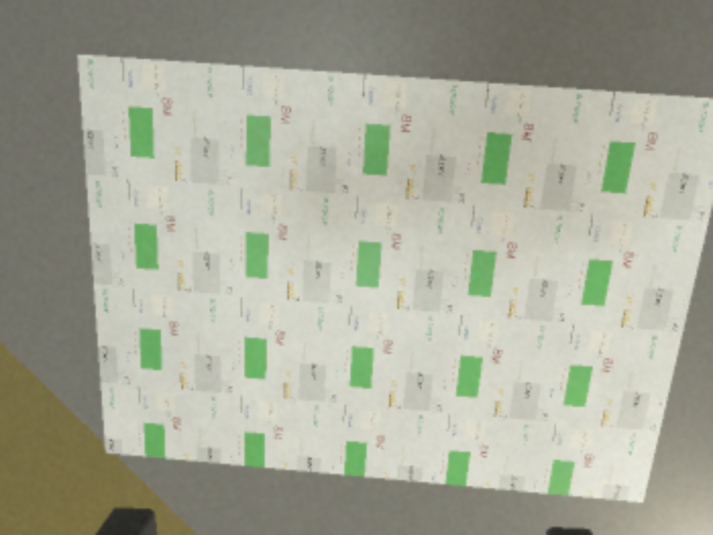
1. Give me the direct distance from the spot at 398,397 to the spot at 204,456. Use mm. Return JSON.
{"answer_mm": 114}
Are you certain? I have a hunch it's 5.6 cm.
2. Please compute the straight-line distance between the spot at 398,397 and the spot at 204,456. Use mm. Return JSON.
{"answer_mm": 114}
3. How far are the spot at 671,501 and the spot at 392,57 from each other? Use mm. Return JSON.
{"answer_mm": 273}
